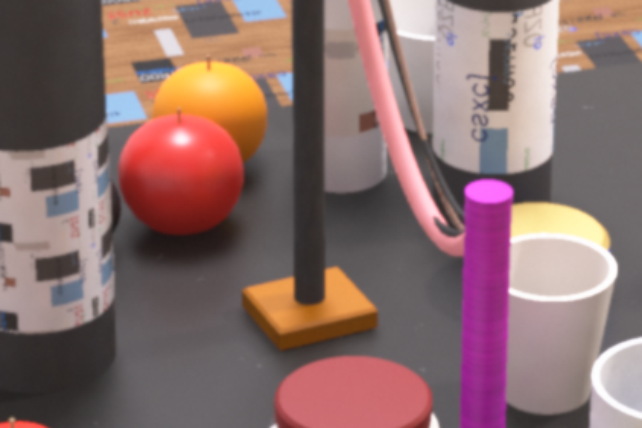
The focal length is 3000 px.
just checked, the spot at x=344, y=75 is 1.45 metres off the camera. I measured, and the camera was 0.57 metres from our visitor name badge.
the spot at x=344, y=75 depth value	1.45 metres.
